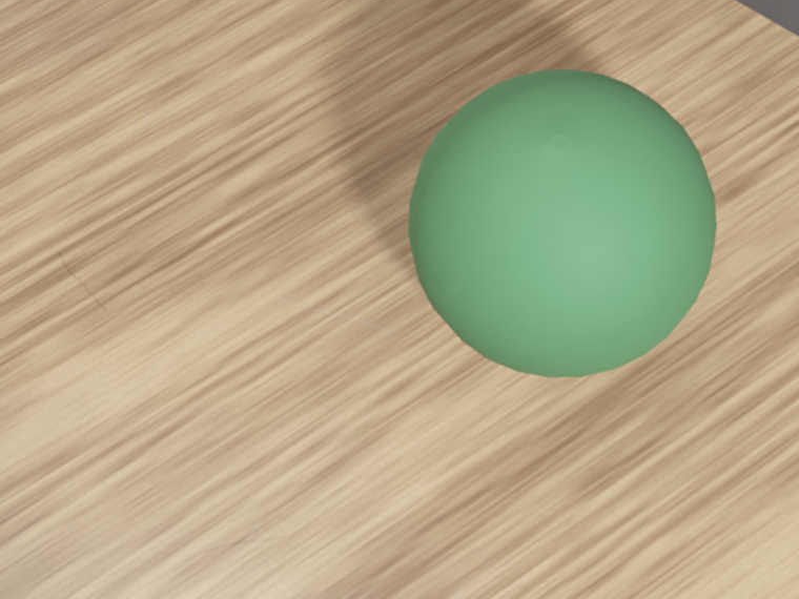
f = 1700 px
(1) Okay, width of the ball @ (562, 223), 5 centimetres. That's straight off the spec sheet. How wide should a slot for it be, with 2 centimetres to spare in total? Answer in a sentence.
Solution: That comes to 7 centimetres.
